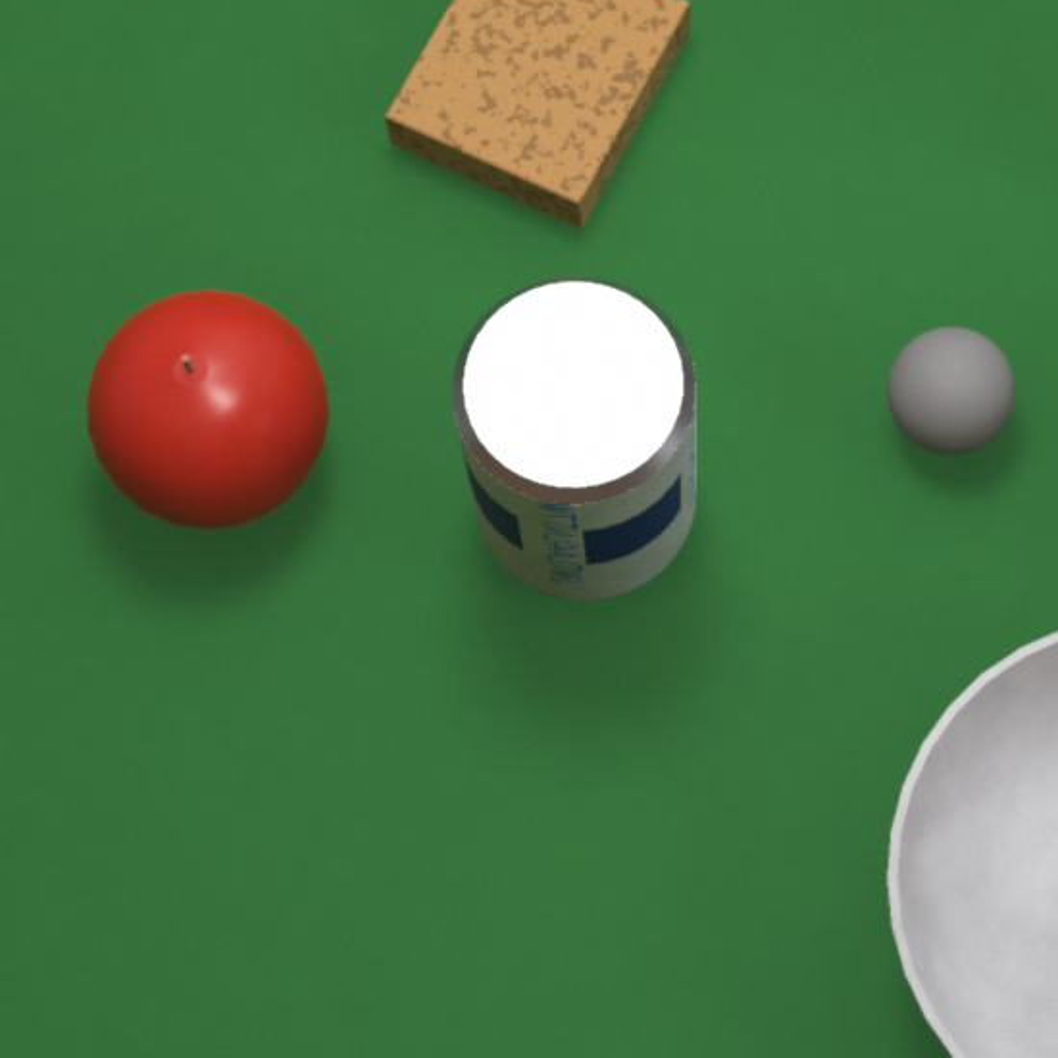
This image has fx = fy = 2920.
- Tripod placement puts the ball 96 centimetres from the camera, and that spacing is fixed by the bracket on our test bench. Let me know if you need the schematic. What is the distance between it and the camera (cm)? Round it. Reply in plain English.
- It's 96 centimetres away.
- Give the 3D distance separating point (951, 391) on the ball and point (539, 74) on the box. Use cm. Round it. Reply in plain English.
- It comes to 19 centimetres.
